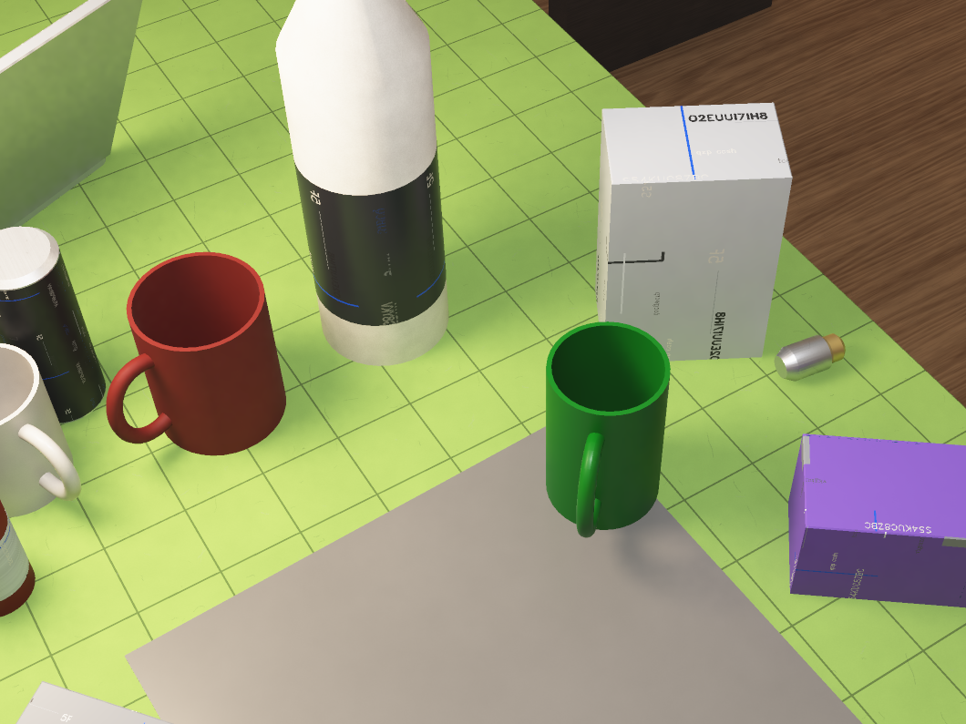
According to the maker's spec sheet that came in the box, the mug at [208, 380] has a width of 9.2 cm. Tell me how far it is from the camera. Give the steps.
Physical size = 9.2 cm (your figure)
Edges: (135, 341), (279, 365)
Size in pixels = sqrt((279 - 135)^2 + (365 - 341)^2) = 146 px
Focal length: about 1480 px
Depth = focal length * physical size / size in pixels = 1480 * 9.2 / 146 = 93.3 cm
